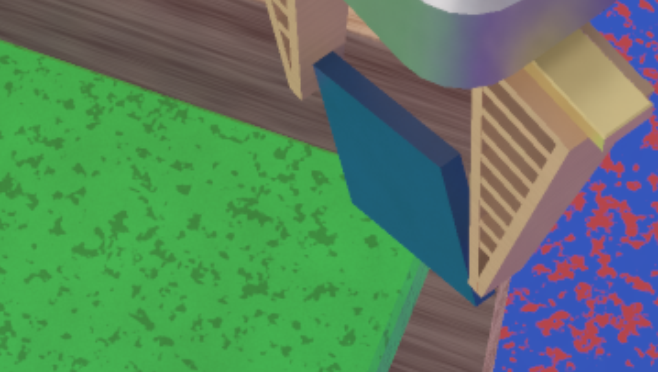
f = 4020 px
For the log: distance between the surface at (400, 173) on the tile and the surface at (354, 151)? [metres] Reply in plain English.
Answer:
Approximately 0.021 metres.
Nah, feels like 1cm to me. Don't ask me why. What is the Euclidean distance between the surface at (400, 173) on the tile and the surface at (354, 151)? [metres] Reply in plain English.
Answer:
Approximately 0.021 metres.
